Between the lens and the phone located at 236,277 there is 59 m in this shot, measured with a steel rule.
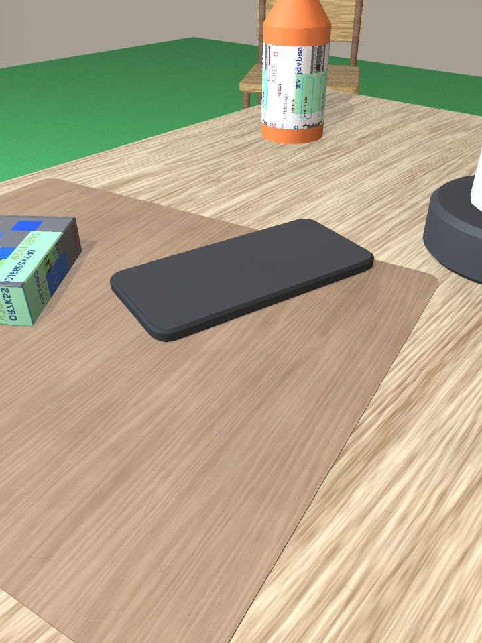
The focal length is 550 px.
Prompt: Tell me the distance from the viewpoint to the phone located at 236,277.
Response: 59 m can't be right. It looks like about 0.34 m.

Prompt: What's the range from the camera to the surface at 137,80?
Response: 4.22 m

